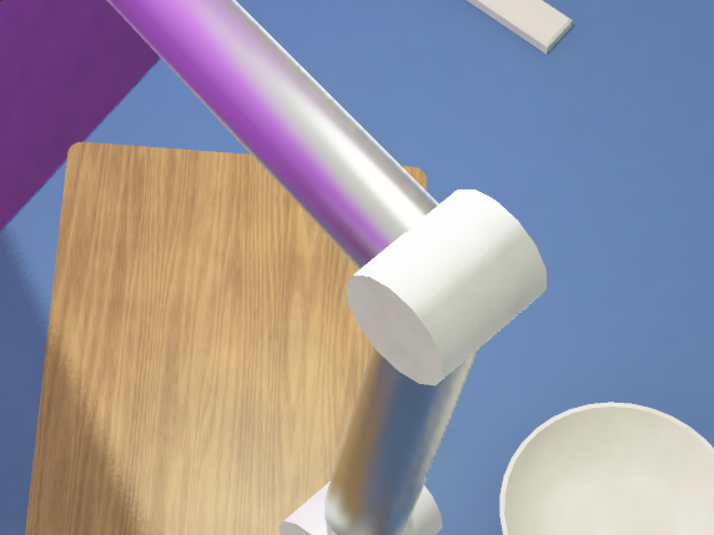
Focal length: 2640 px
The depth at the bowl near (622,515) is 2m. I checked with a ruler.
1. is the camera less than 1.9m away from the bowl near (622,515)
No.
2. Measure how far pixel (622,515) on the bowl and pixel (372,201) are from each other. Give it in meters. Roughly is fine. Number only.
0.6
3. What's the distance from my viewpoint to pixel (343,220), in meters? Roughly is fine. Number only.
1.5
